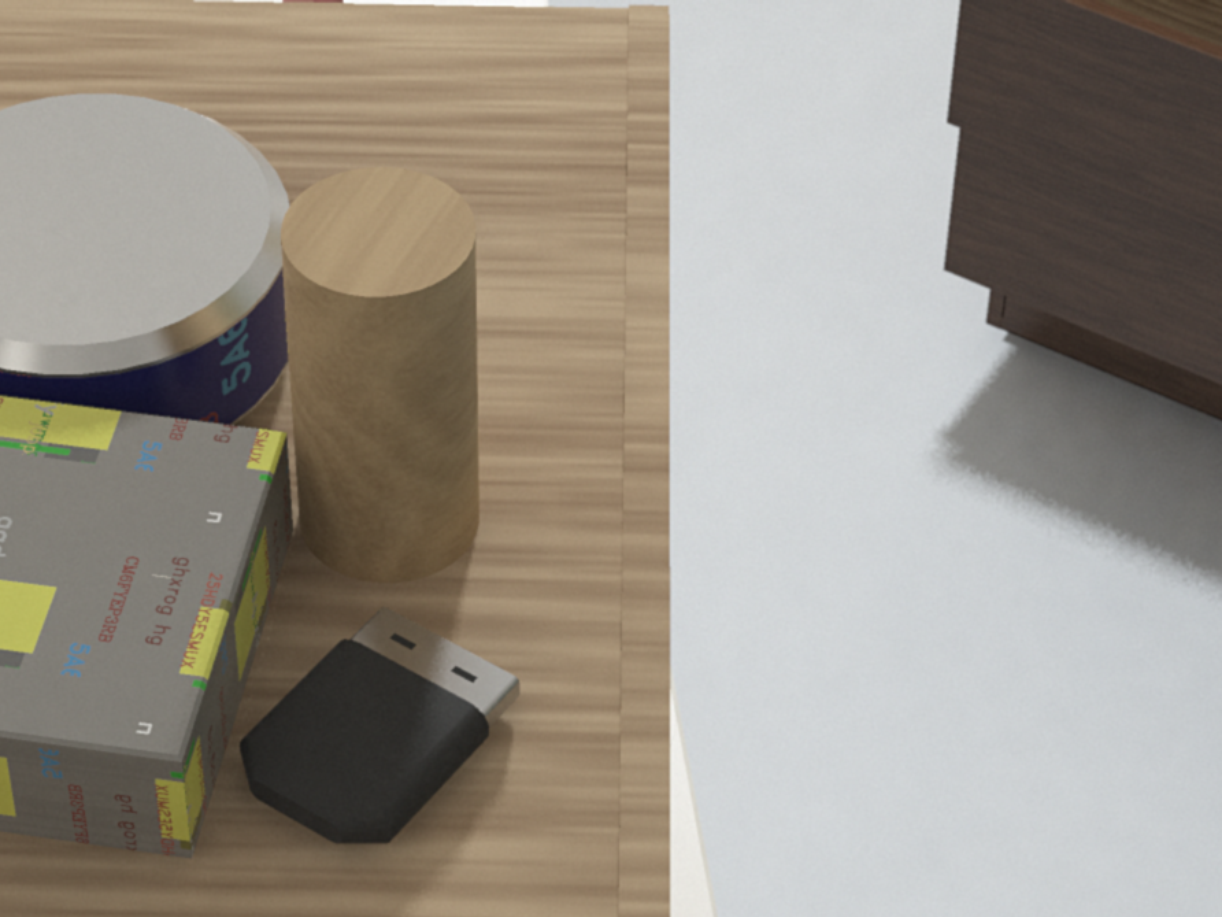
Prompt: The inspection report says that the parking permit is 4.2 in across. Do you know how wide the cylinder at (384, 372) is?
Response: Approx. 1.4 in.

